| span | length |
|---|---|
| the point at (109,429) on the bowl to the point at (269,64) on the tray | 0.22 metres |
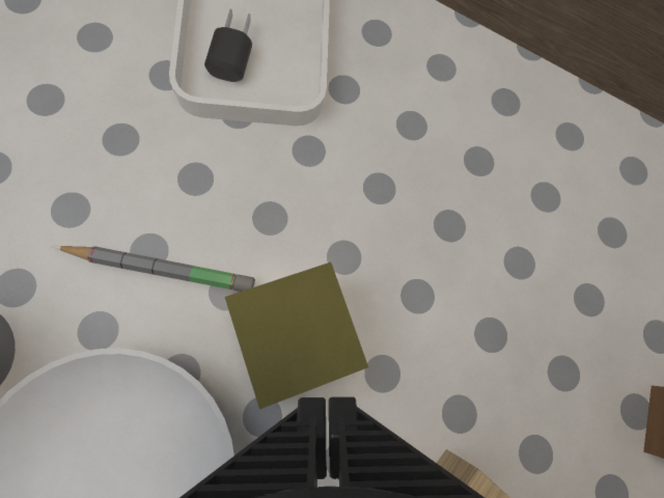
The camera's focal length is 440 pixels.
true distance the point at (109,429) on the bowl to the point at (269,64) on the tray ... 0.22 metres
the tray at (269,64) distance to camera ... 0.268 metres
